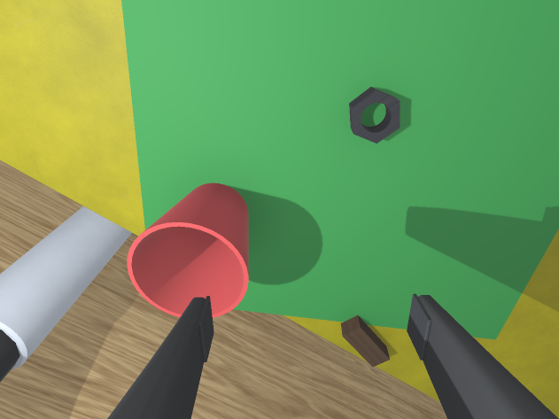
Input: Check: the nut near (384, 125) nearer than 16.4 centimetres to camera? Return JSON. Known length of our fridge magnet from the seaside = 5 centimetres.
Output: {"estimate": false}
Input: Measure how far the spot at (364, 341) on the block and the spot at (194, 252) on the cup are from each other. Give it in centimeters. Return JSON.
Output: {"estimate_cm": 19}
